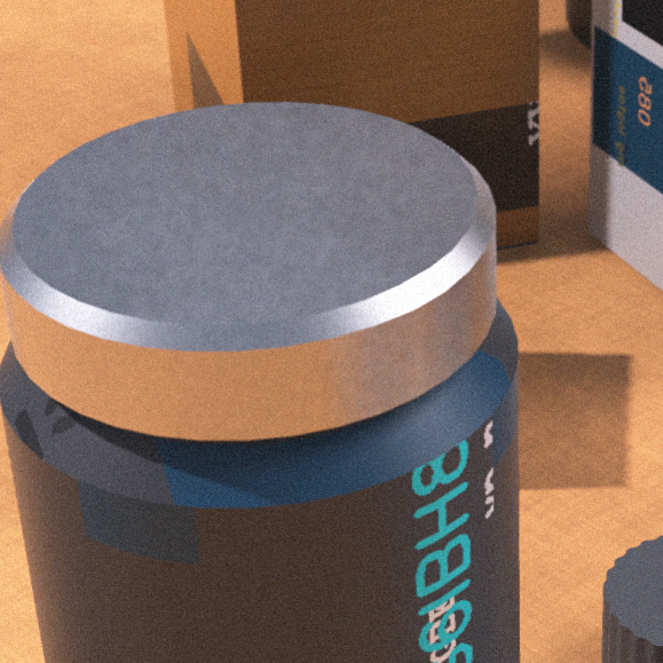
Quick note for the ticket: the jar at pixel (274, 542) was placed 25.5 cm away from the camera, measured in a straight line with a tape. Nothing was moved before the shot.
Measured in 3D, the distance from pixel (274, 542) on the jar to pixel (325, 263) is 3.5 cm.
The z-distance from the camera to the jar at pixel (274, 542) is 25.5 cm.
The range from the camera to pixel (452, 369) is 26 cm.
